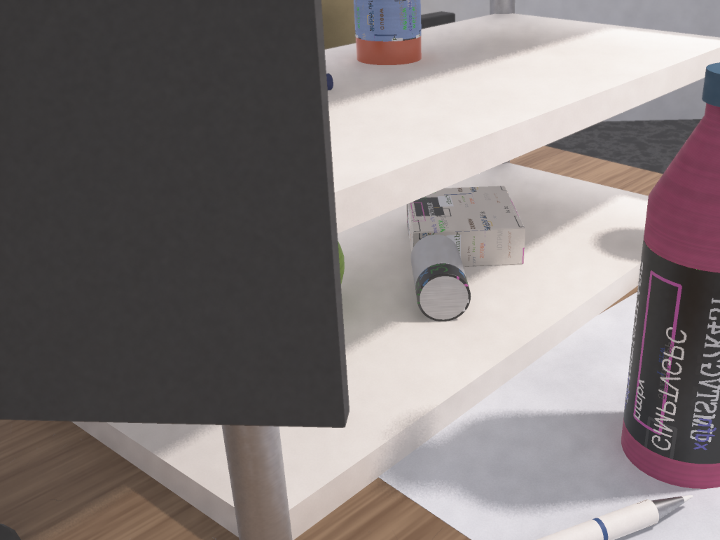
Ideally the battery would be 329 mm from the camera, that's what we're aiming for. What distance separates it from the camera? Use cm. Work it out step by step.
True span ≈ 3.1 cm
Edge pixels: (415, 284), (463, 271)
Span in the image = √((463 - 415)² + (284 - 271)²) = 50 px
Focal length ≈ 840 px
Distance = focal length · true span / span in the image = 840 · 3.1 / 50 = 52.1 cm
